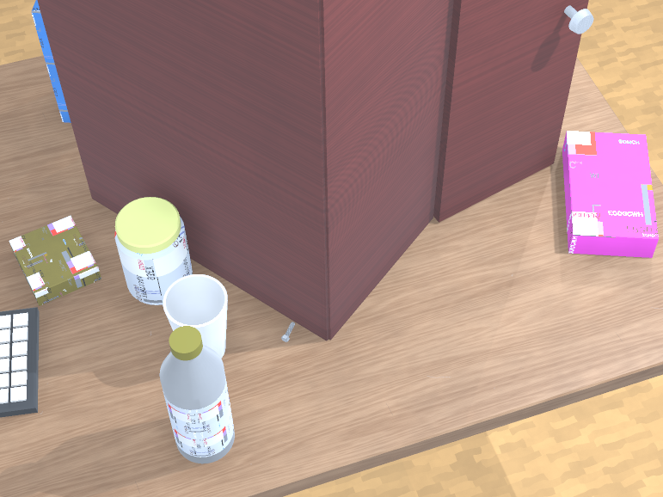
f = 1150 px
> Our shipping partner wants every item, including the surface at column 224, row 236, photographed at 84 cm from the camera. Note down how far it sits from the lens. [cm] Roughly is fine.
127 cm.
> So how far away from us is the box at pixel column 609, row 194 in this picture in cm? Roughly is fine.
137 cm.
